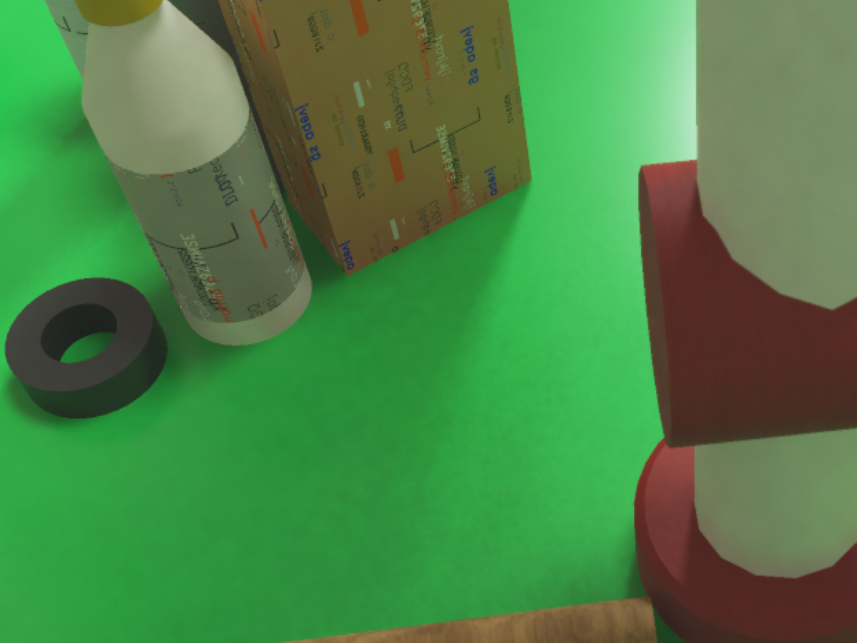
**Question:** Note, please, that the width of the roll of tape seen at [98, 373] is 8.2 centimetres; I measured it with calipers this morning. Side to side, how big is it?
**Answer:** 8.2 centimetres.

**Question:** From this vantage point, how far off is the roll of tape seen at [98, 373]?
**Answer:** 72.7 centimetres.

